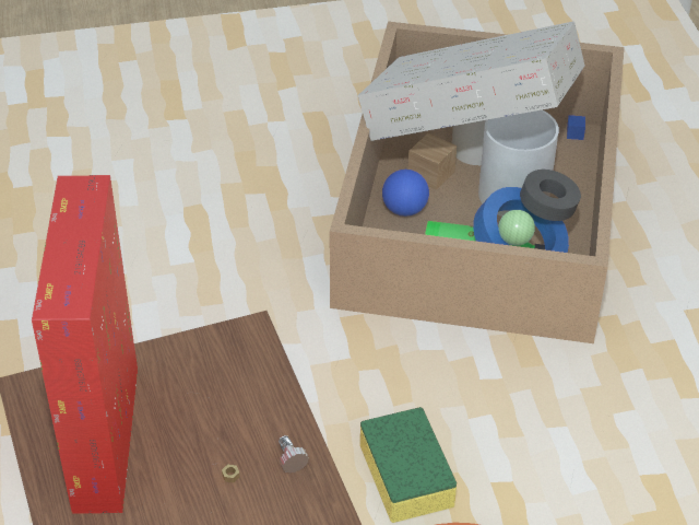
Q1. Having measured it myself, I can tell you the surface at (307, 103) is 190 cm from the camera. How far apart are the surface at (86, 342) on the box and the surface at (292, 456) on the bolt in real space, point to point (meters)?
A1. 0.28 m

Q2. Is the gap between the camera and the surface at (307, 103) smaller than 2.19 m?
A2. yep

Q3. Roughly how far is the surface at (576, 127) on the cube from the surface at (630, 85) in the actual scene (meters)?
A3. 0.15 m

